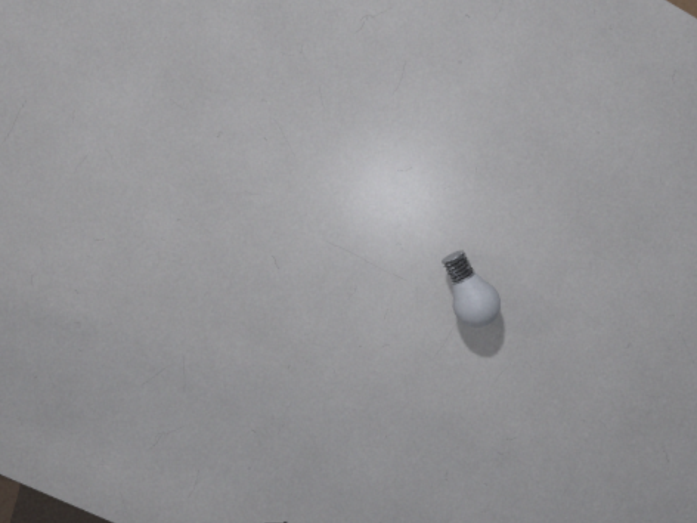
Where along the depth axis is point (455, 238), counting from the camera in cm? 33 centimeters or so.
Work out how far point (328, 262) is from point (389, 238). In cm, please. Roughly 4 centimeters in a straight line.
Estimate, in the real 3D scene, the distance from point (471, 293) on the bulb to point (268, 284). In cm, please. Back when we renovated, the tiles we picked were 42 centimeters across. My estimate is 11 centimeters.
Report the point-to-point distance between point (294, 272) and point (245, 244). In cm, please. Straight line: 3 centimeters.
